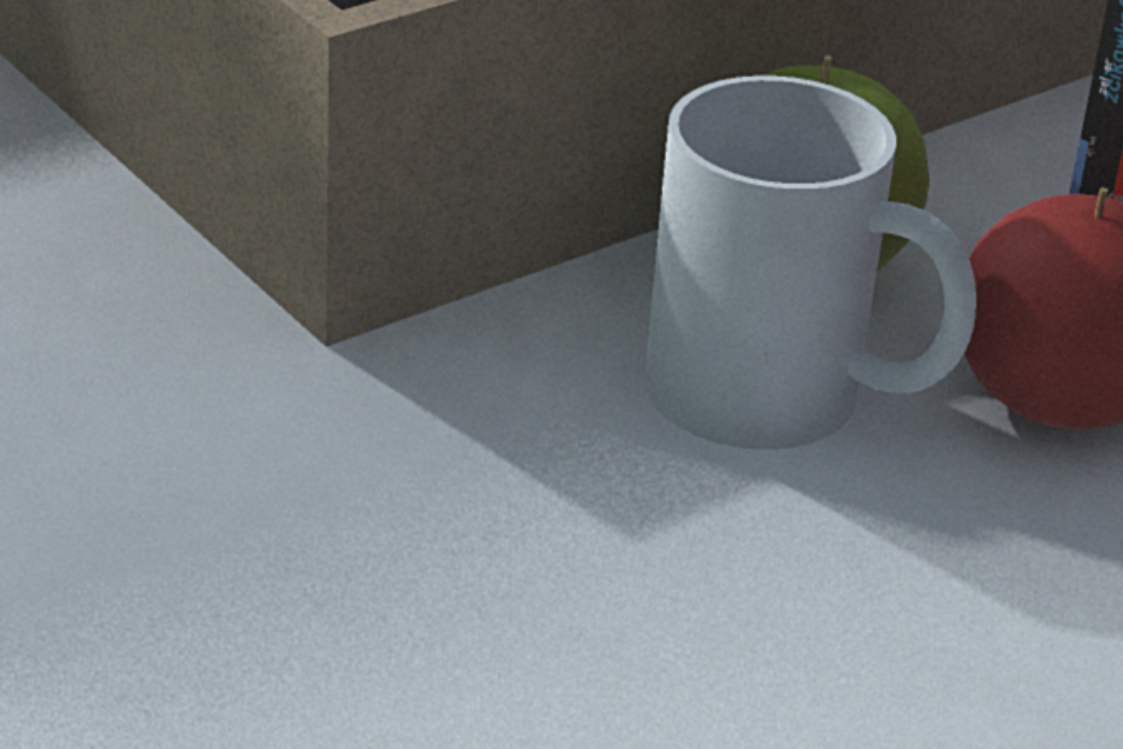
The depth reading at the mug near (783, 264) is 32 in.
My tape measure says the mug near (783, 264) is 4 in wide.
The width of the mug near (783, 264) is 4 in.
